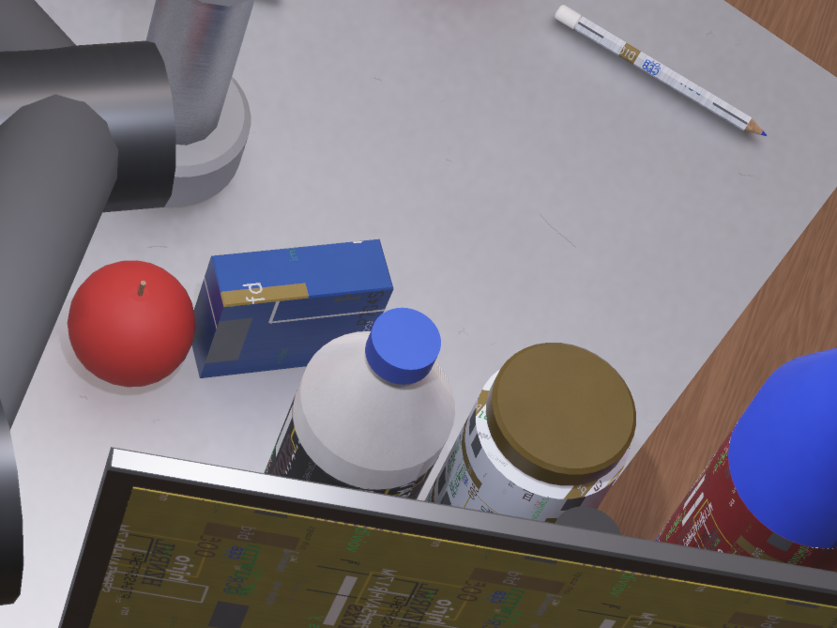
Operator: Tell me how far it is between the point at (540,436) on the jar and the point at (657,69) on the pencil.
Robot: The point at (540,436) on the jar and the point at (657,69) on the pencil are 0.346 m apart.
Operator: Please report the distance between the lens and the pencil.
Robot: The distance between the lens and the pencil is 1.475 m.
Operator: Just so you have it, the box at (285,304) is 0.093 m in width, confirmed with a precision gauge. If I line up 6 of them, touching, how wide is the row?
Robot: That would be 0.558 m.
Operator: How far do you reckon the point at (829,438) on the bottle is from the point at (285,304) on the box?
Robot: Measured in 3D, the distance from the point at (829,438) on the bottle to the point at (285,304) on the box is 0.28 m.
